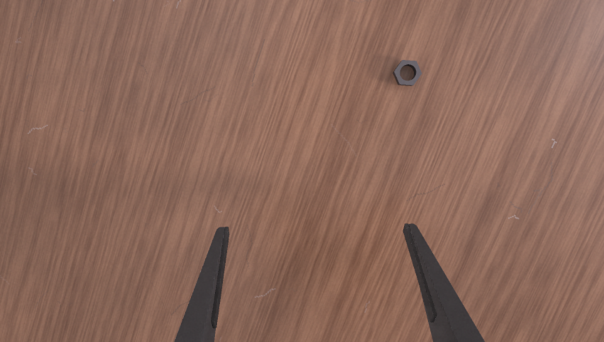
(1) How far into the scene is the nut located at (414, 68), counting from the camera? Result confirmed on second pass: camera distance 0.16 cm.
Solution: About 0.161 metres, going by the photo. Is 0.16 cm a typo?
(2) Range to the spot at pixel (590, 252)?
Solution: 0.168 metres
